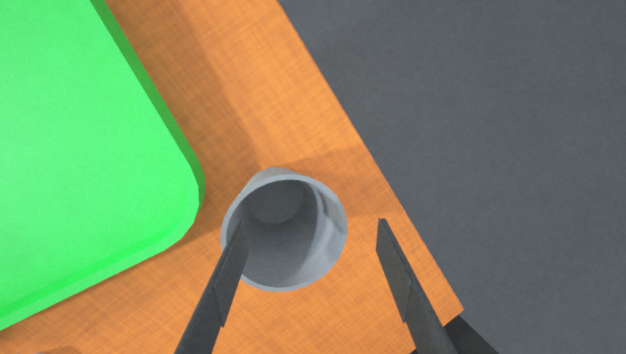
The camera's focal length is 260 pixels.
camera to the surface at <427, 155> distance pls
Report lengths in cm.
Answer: About 97 centimetres.
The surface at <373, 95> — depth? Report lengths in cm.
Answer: About 86.9 centimetres.
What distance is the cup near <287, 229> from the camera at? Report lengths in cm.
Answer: About 21.3 centimetres.
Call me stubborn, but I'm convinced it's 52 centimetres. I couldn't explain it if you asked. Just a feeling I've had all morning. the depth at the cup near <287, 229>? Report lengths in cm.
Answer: About 21.3 centimetres.
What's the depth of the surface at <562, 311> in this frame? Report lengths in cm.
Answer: About 139.2 centimetres.
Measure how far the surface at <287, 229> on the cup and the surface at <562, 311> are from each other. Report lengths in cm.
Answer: About 192.7 centimetres.
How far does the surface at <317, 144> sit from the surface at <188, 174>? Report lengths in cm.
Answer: About 10.1 centimetres.
